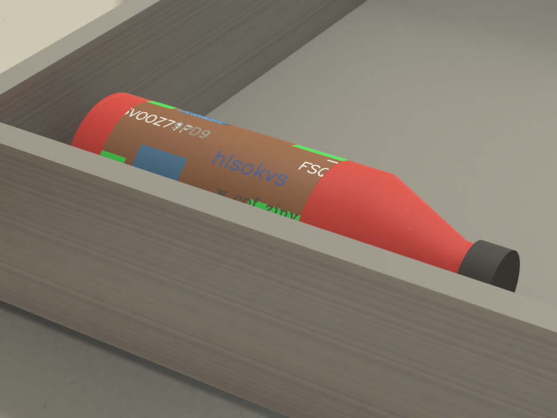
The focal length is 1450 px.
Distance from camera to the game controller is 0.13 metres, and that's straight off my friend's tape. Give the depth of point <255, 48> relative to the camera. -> 0.725 metres
